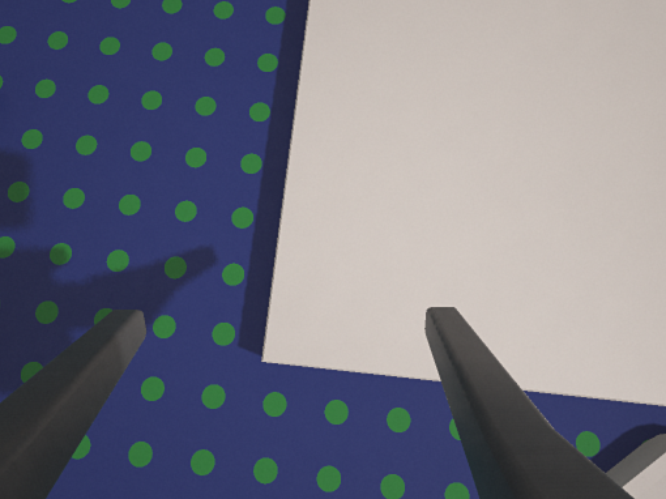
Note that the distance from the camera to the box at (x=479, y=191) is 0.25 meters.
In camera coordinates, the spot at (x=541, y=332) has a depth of 0.24 meters.
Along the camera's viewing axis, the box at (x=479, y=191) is 0.25 meters out.
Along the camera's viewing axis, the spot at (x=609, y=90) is 0.26 meters out.
